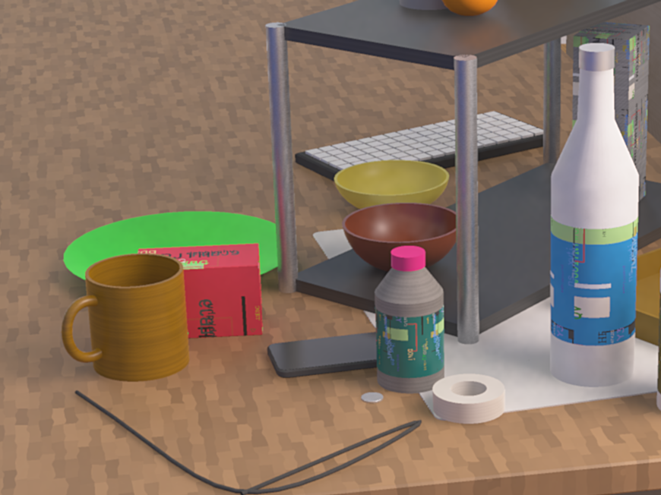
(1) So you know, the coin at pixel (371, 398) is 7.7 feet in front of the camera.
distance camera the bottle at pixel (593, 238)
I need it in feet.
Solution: 7.5 feet.
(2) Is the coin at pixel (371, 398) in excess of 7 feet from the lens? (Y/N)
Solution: Y.
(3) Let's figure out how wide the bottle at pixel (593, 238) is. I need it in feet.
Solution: 0.3 feet.
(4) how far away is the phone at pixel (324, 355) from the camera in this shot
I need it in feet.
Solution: 8 feet.
